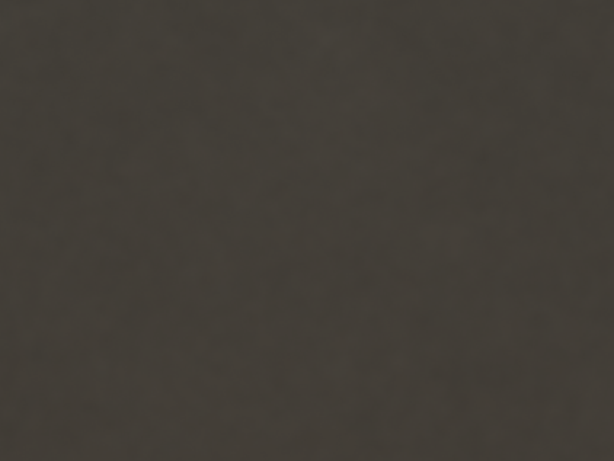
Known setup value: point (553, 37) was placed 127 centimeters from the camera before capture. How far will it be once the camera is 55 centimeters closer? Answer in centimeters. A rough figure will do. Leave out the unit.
72
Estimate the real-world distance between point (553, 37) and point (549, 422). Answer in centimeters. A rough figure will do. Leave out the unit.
11
